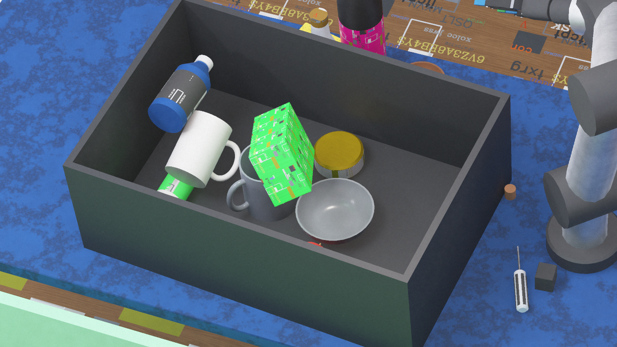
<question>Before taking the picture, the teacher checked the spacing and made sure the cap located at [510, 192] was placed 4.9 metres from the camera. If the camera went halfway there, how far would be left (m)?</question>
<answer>That comes to 2.45 metres.</answer>
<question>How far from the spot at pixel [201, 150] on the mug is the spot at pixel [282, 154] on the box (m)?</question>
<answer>Straight line: 0.31 metres.</answer>
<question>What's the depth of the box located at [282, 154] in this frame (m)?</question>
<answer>The camera is 4.61 metres from the box located at [282, 154].</answer>
